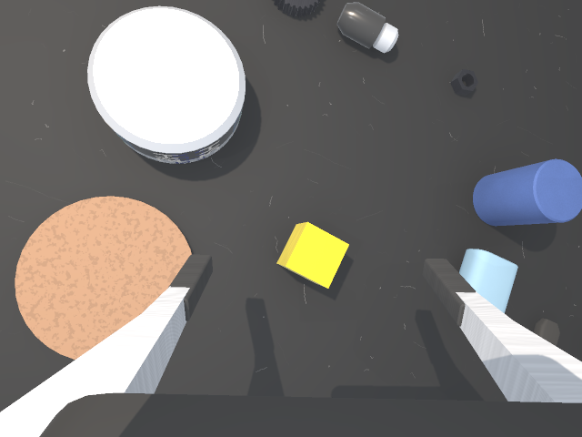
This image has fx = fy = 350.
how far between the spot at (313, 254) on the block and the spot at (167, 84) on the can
Roughly 127 mm
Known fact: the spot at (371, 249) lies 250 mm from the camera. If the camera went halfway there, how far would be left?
125 mm
